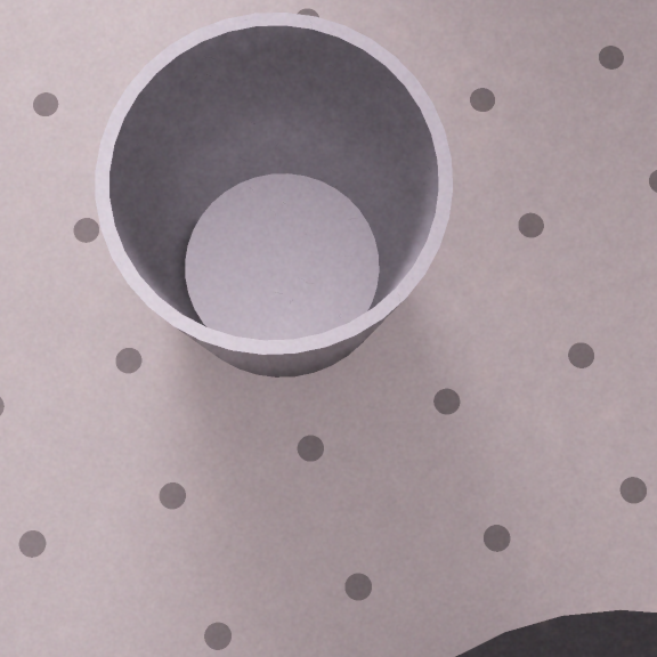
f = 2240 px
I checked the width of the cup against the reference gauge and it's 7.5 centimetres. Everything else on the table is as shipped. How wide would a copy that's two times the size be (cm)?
15 centimetres
